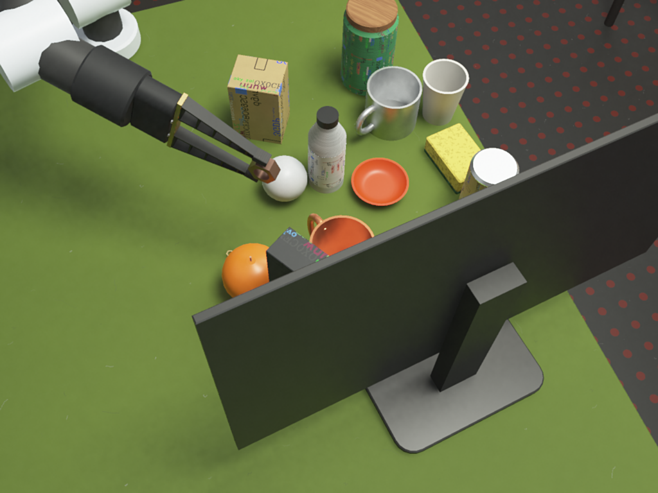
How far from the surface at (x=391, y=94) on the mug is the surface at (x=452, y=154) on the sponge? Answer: approx. 15.5 cm
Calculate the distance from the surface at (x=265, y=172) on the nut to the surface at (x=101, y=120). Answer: approx. 40 cm
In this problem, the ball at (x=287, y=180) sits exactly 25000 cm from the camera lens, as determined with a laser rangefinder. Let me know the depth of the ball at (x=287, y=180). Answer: That 25000 cm doesn't fit this picture. I'd estimate 107.1 cm.
